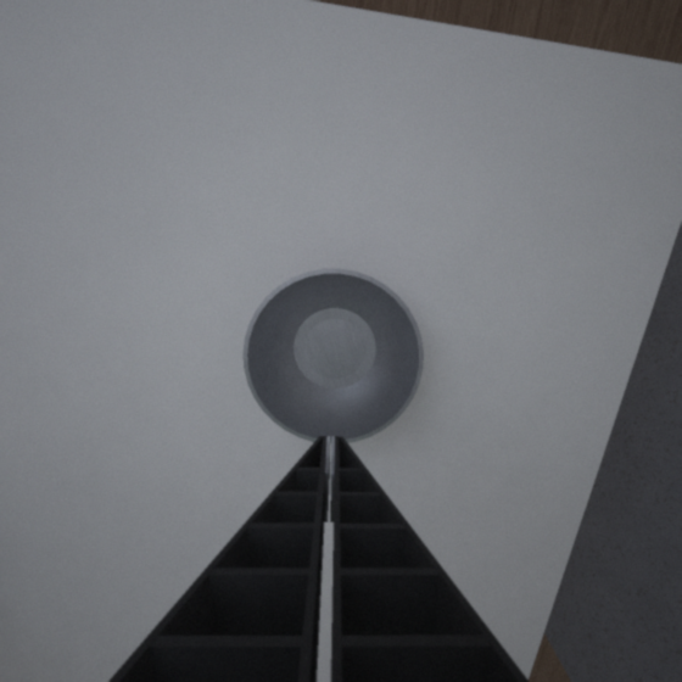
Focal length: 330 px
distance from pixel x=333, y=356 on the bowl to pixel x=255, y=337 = 6 cm
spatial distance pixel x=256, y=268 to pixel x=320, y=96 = 13 cm
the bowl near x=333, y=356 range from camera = 26 cm
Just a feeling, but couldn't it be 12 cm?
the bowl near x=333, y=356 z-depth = 26 cm
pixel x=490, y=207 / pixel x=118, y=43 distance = 28 cm
